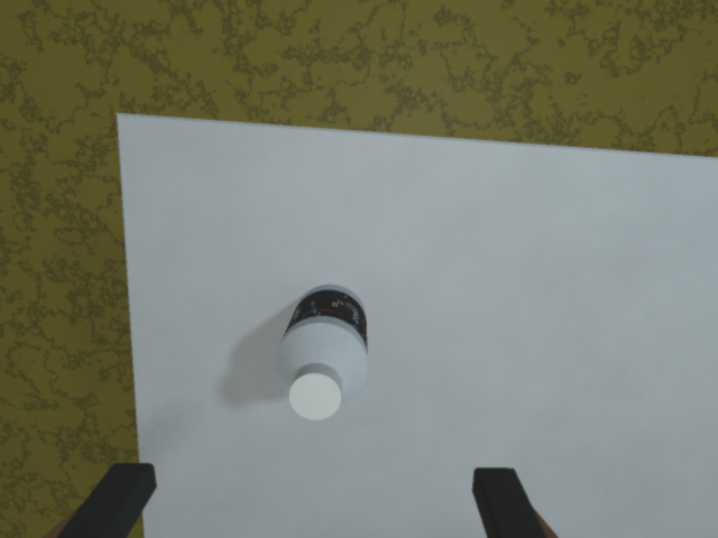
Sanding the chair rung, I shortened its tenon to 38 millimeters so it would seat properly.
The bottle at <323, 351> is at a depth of 269 millimeters.
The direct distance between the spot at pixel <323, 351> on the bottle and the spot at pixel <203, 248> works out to 154 millimeters.
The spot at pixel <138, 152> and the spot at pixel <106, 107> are 1077 millimeters apart.
